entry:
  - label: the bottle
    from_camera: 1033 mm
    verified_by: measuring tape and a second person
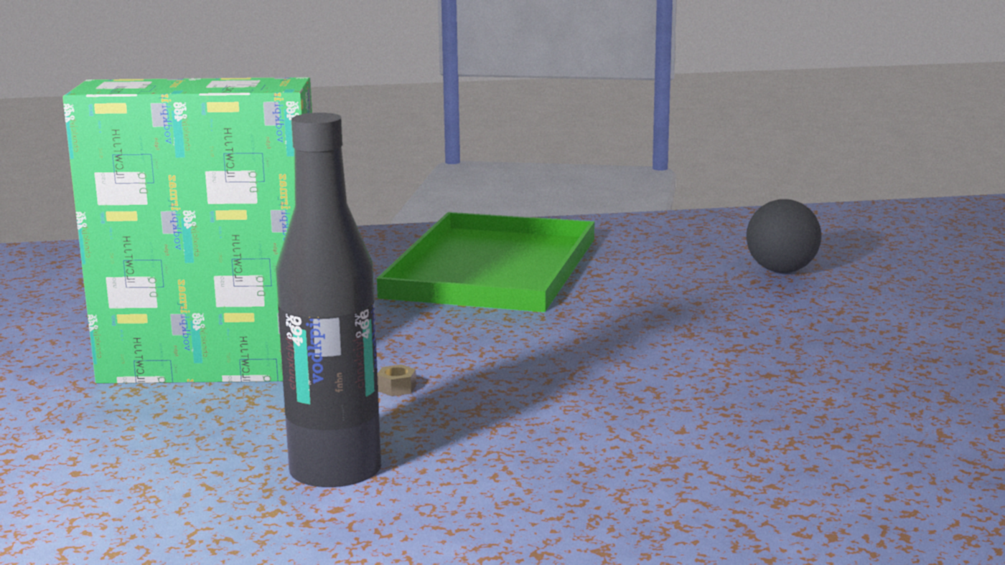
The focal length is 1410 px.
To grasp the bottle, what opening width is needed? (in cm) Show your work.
Depth = 103.3 cm, as given
Opposite edges: (277, 302), (373, 297)
Apparent size = √((373 - 277)² + (302 - 297)²) = 96 px
Actual size = depth · apparent size / focal length = 103.3 · 96 / 1410 = 7.0 cm
